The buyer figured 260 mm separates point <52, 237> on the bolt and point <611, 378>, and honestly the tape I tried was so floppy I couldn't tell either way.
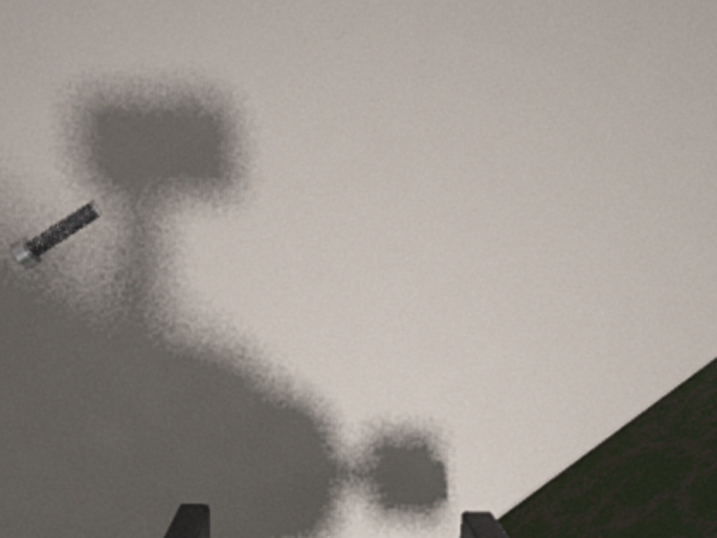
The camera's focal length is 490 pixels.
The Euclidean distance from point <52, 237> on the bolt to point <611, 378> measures 235 mm.
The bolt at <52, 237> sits 192 mm from the camera.
